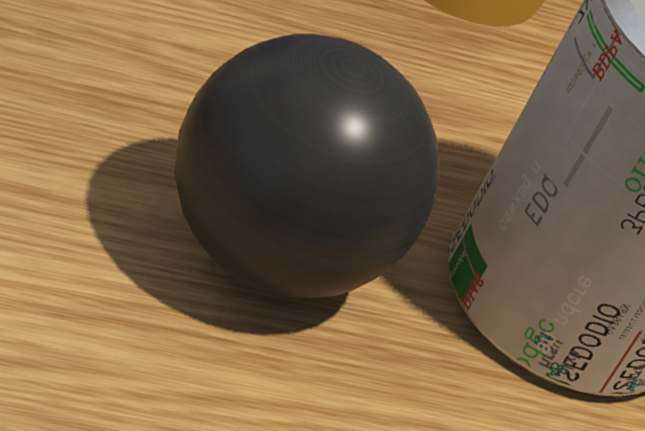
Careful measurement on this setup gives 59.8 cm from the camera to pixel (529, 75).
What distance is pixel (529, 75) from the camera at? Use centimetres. 59.8
